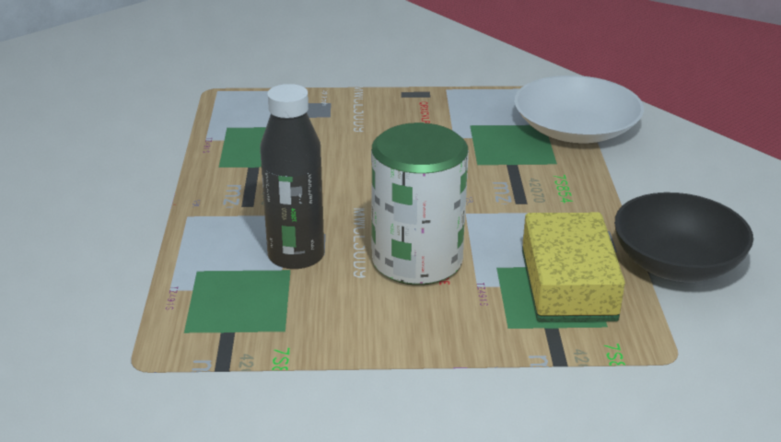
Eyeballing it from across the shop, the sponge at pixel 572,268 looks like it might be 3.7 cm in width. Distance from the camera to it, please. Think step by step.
Actual span ≈ 7.6 cm
Endpoints: (525, 267), (619, 267)
Span in the image = 619 − 525 = 94 px
Focal length ≈ 1070 px
Distance = focal length × actual span ÷ span in the image = 1070 × 7.6 ÷ 94 = 86.5 cm
